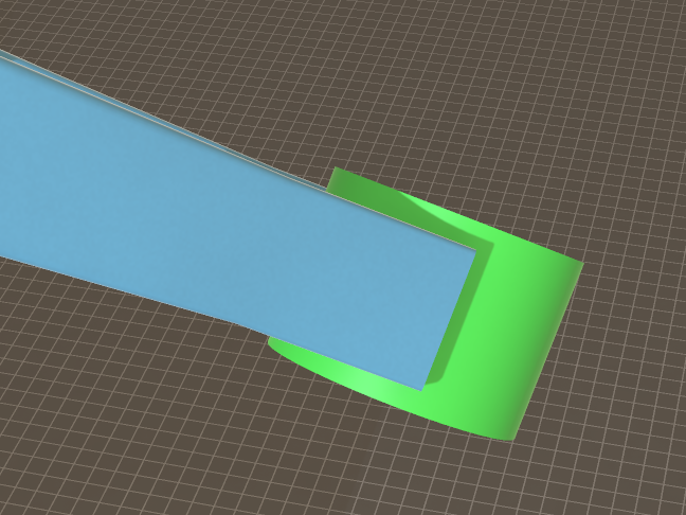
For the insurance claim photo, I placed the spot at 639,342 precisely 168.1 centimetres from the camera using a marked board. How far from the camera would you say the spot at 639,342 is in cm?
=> 168.1
